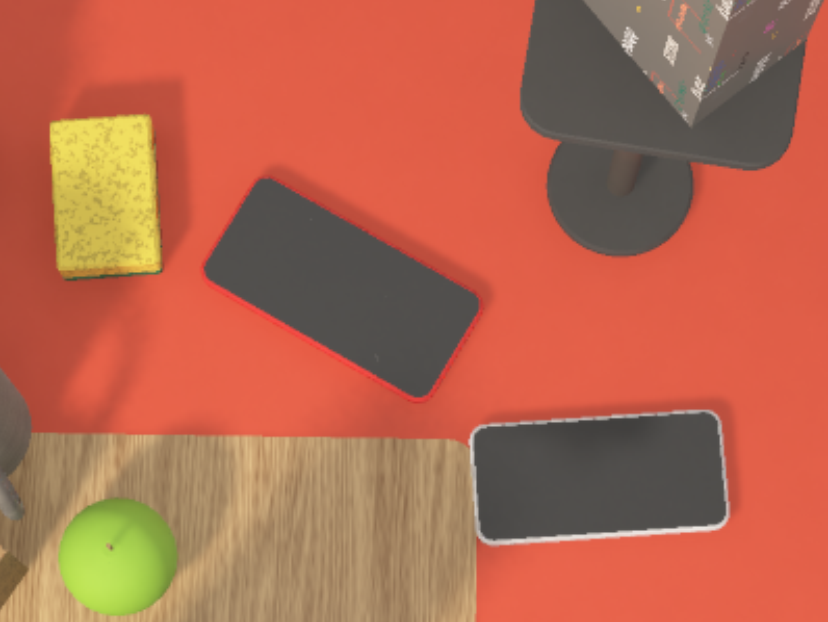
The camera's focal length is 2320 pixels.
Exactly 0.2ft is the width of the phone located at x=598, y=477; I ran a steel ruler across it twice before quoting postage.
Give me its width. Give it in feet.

0.2ft.

